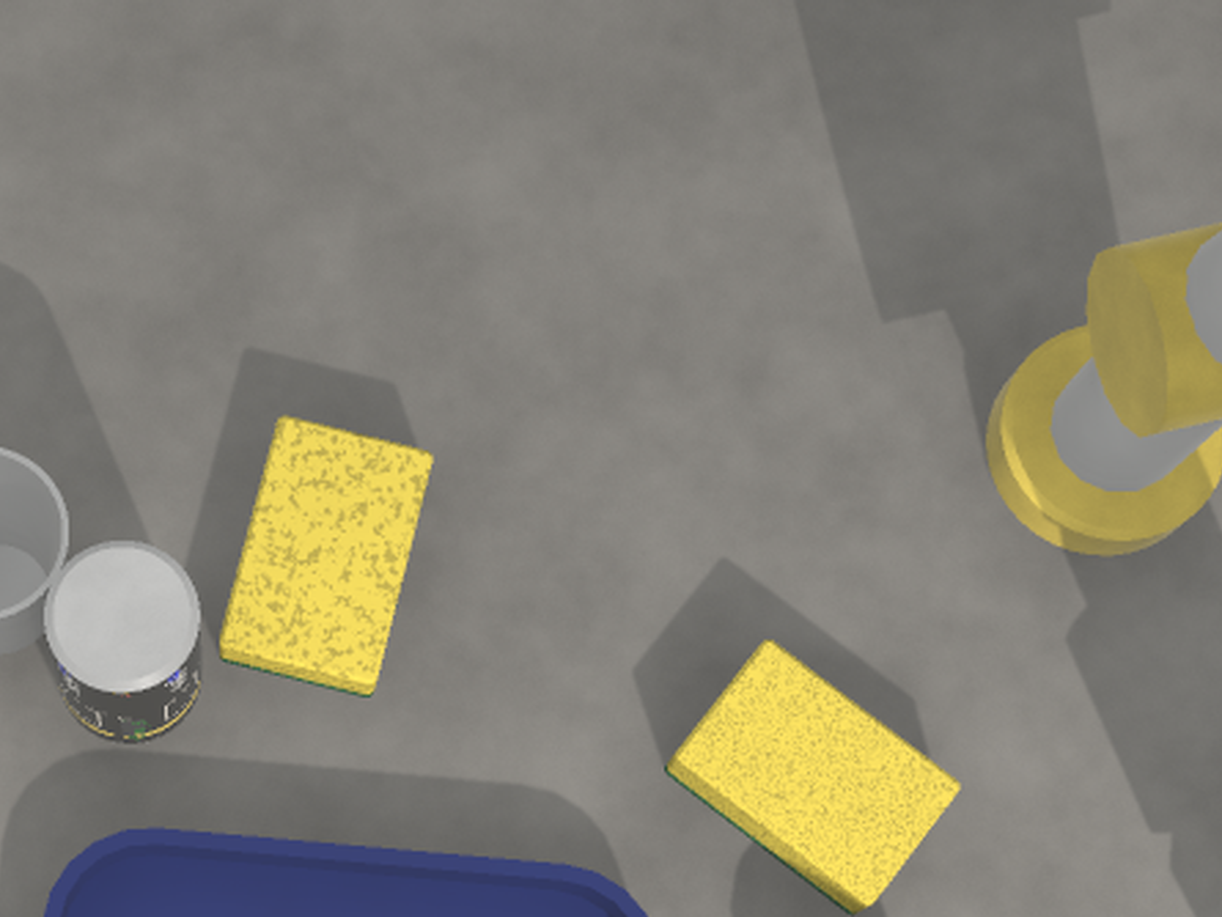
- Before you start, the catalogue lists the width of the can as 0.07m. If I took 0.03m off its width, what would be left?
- 0.04m.
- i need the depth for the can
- 1.38m.
